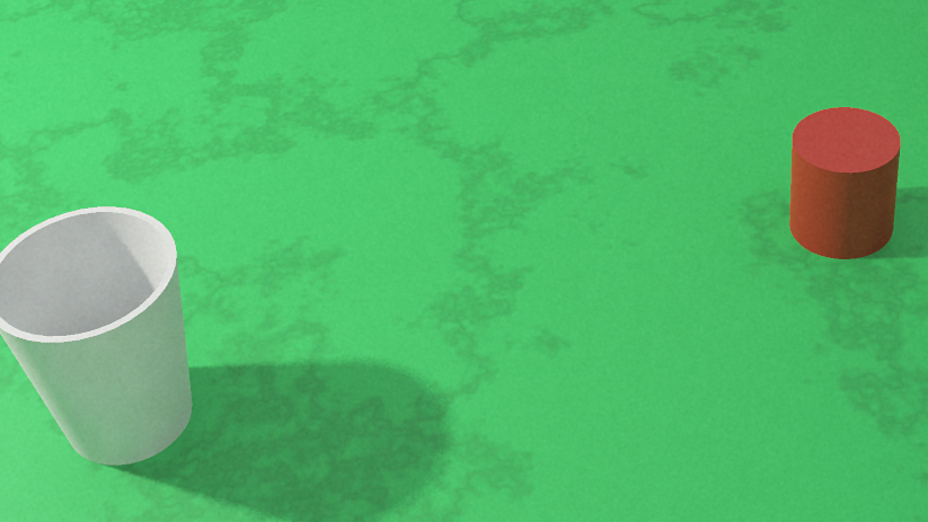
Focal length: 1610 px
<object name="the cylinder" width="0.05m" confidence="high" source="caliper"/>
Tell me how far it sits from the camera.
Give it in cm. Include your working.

Real size = 5.0 cm (from the question)
Edges: (790, 181), (896, 184)
Size in pixels = √((896 - 790)² + (184 - 181)²) = 106 px
Depth = focal length · real size / size in pixels = 1610 · 5.0 / 106 = 75.9 cm
